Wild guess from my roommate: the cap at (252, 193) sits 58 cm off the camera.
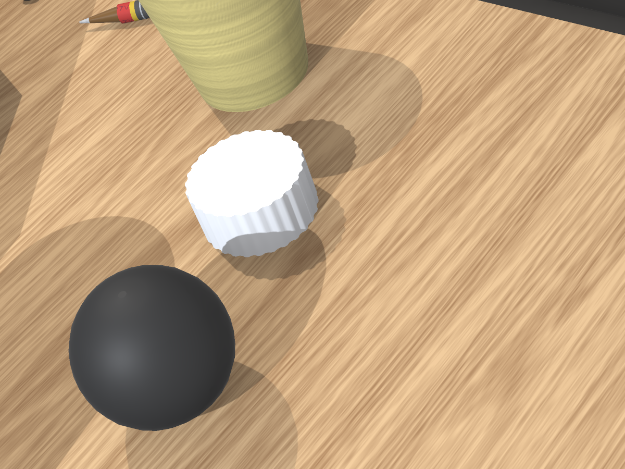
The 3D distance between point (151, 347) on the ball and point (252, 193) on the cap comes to 9.7 cm.
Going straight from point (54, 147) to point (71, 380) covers 14.6 cm.
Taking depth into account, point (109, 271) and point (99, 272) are 0.4 cm apart.
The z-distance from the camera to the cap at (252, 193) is 44.1 cm.
